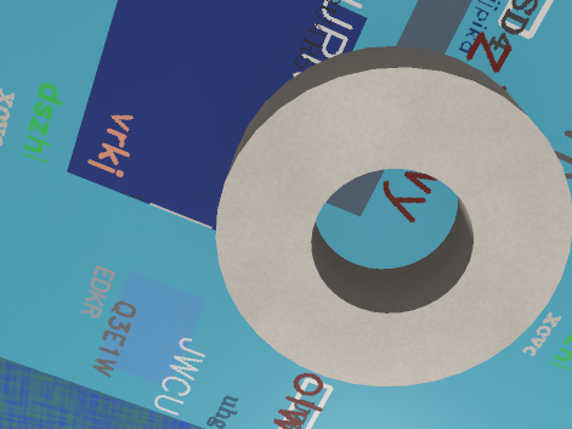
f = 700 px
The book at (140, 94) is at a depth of 14.8 centimeters.
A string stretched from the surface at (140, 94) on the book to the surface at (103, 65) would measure 0.9 centimeters.
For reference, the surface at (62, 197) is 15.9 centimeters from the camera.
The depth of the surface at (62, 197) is 15.9 centimeters.
